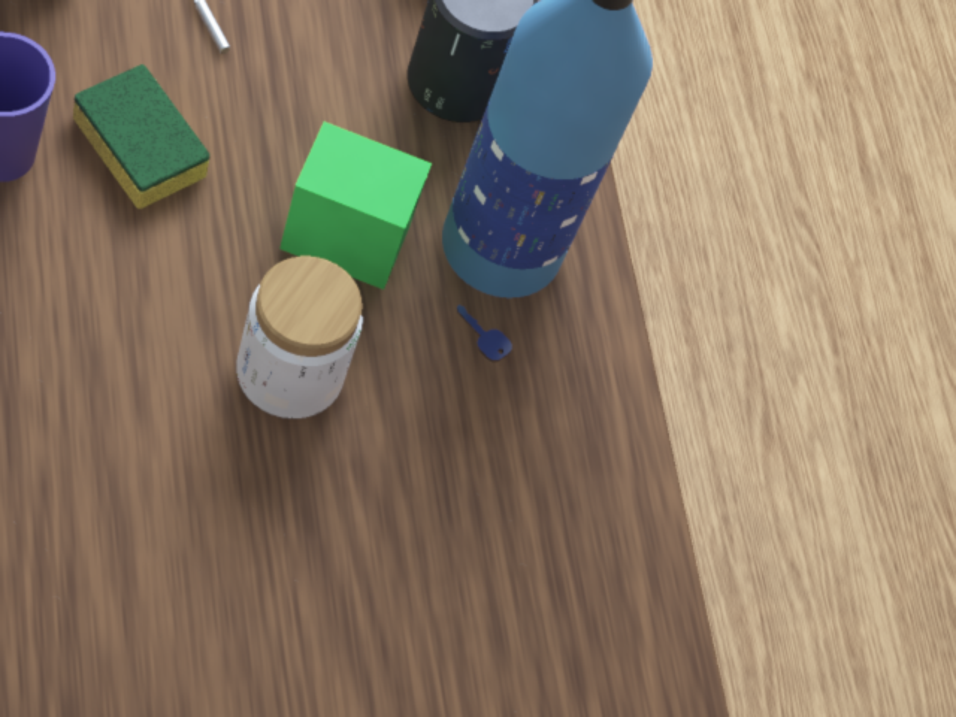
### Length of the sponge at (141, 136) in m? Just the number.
0.09

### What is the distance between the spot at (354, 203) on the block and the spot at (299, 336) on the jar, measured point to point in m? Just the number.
0.12

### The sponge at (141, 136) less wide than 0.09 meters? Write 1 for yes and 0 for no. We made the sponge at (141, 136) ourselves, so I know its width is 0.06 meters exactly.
1

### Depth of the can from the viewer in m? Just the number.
1.49

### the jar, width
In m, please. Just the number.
0.07

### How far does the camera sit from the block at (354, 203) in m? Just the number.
1.41

